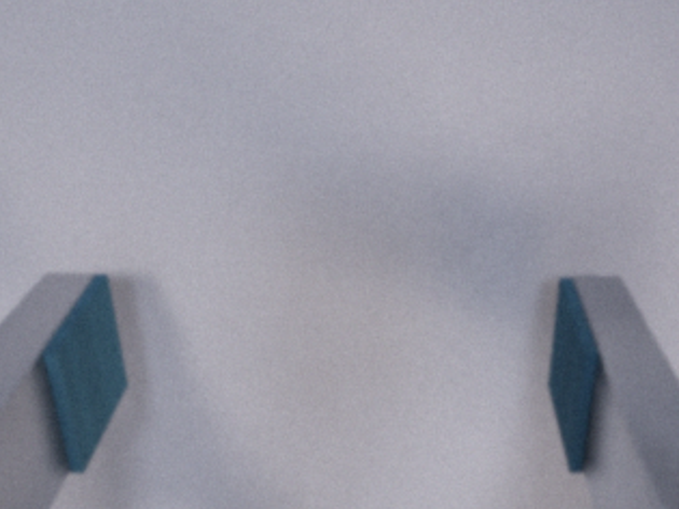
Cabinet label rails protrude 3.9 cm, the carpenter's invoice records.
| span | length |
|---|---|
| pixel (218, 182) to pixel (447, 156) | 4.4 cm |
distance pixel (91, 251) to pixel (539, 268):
9 cm
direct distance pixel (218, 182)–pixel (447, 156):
4.4 cm
